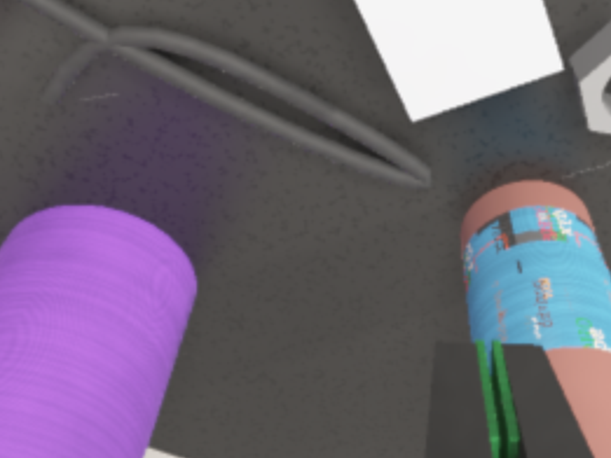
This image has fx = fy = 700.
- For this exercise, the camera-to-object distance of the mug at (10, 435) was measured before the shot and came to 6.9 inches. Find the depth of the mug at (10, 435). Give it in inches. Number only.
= 6.9
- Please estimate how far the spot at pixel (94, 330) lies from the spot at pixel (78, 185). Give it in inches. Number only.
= 1.9
